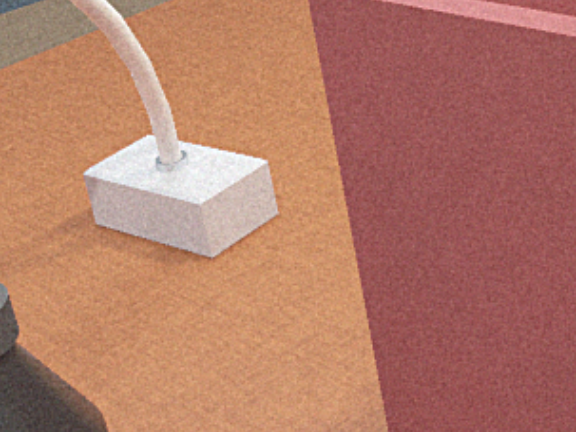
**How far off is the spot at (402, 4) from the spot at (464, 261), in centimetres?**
About 9.2 centimetres.

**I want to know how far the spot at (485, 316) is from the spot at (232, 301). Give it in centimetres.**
That's roughly 28 centimetres.

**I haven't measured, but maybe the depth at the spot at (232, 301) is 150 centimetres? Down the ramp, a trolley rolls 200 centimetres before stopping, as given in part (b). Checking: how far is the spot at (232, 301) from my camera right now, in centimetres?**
It's 74.5 centimetres away.

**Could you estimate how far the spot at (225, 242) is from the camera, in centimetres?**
79.4 centimetres from the camera.

